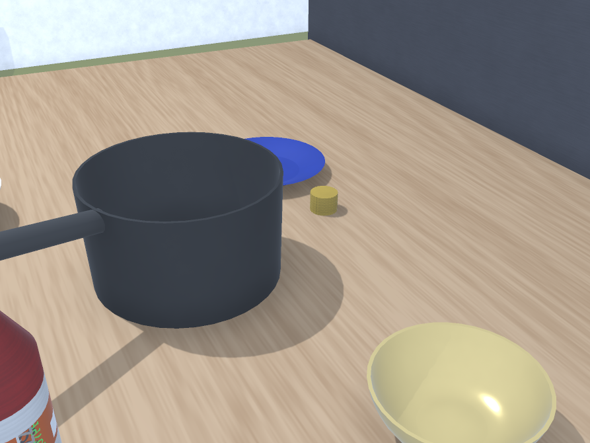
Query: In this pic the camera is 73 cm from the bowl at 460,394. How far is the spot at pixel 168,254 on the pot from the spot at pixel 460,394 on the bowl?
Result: roughly 37.3 cm
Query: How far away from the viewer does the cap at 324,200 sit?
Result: roughly 107.9 cm
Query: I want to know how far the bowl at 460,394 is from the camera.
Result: 73 cm
